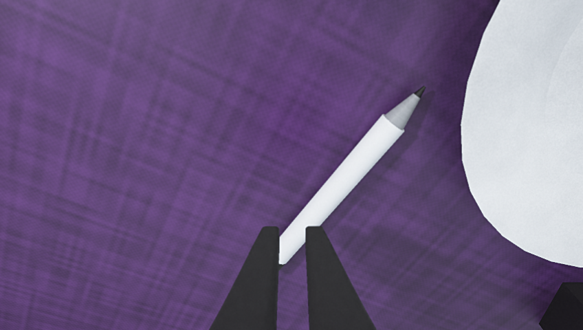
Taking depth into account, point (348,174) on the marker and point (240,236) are 7.4 centimeters apart.
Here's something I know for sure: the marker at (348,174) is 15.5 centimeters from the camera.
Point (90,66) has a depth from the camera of 14.2 centimeters.
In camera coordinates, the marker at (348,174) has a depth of 15.5 centimeters.
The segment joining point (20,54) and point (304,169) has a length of 13.2 centimeters.
